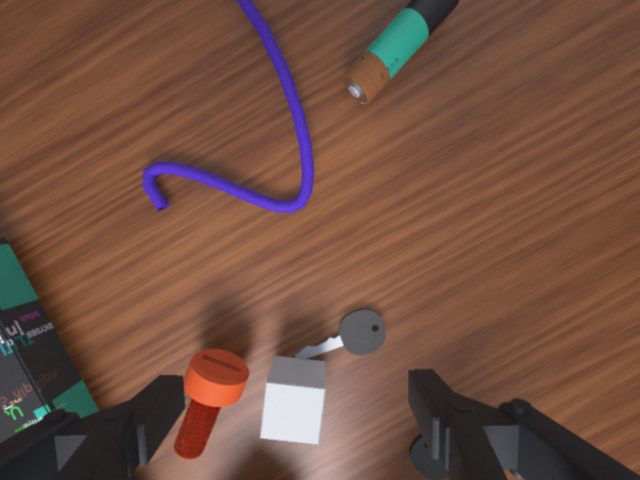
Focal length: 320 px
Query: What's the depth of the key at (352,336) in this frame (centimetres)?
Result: 17.5 centimeters.
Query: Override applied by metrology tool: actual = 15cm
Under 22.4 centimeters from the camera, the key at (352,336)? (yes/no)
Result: Yes.
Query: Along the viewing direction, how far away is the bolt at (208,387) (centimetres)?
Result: 12.8 centimeters.
